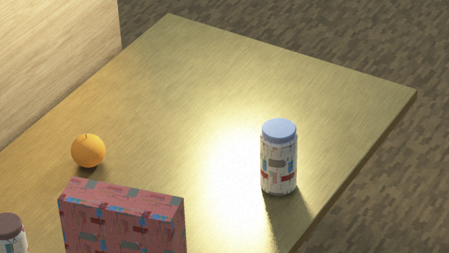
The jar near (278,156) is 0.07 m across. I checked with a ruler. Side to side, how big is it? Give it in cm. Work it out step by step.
Physical size = 7.0 cm (given)
So the width is 7.0 cm.
